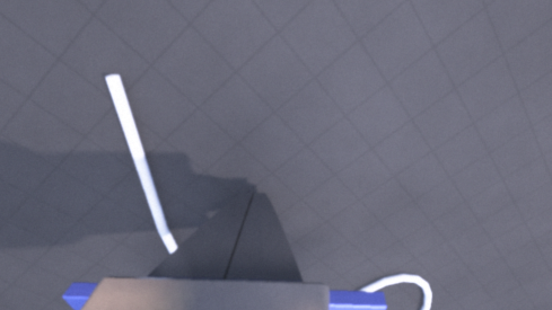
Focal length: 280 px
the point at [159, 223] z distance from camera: 15.6 centimeters.
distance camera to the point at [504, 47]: 11.5 centimeters.
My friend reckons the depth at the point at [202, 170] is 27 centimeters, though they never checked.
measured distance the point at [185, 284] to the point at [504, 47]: 15.8 centimeters.
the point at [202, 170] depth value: 14.6 centimeters.
